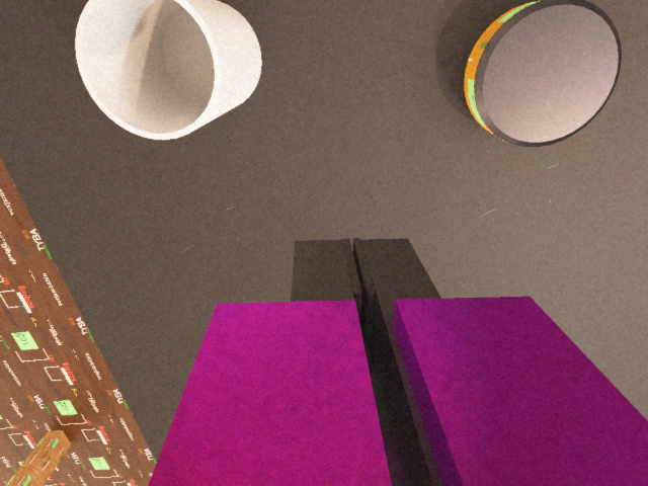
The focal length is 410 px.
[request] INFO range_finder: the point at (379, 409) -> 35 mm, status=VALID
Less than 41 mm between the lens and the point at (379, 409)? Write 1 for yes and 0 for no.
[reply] 1
